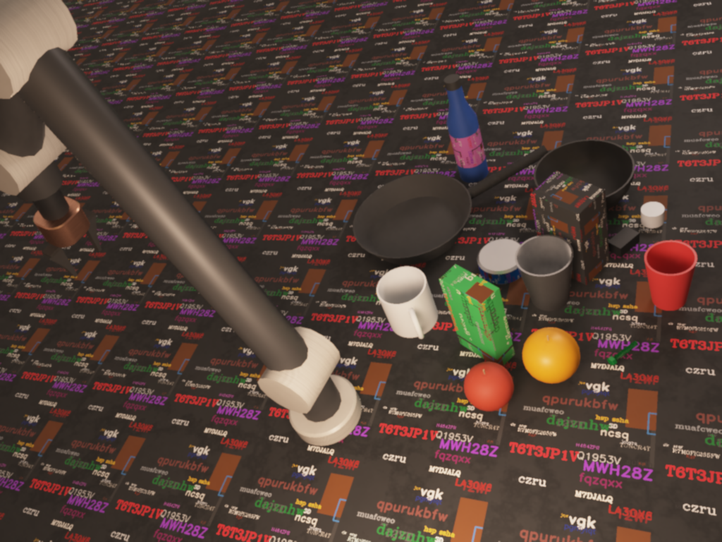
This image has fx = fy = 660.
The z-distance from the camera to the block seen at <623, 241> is 112.2 centimeters.
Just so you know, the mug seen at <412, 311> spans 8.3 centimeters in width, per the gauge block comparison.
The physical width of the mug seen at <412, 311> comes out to 8.3 centimeters.
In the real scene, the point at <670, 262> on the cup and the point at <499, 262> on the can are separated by 27.2 centimeters, point to point.
